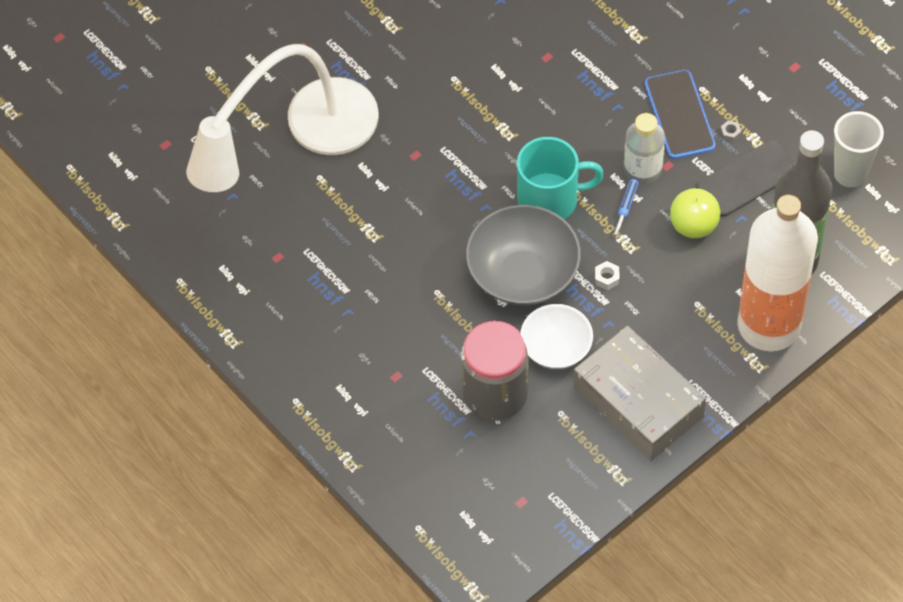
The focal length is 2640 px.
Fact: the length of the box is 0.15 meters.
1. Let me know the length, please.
0.15 meters
